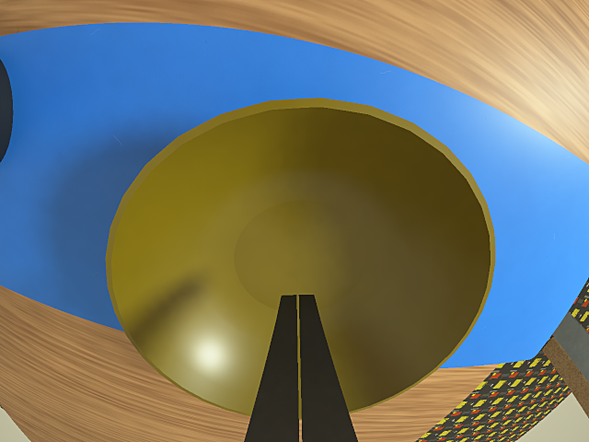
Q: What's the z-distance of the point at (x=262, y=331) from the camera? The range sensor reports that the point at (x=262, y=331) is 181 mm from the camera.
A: 181 mm
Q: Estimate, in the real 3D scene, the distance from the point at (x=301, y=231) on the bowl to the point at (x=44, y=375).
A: roughly 356 mm
